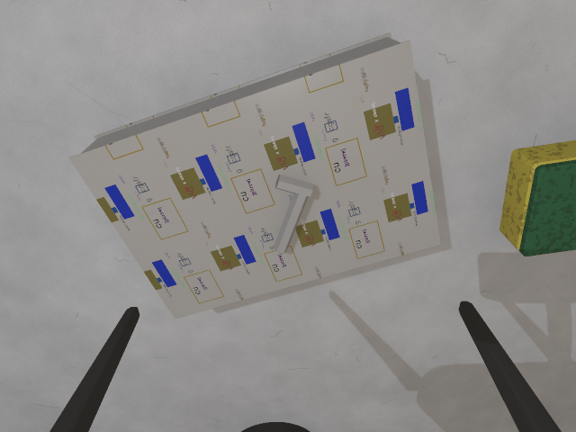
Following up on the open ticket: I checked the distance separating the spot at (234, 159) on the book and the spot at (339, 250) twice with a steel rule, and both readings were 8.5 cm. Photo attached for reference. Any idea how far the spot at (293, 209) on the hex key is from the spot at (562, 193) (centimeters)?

15.7 cm

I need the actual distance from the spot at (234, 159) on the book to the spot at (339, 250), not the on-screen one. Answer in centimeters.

8.5 cm

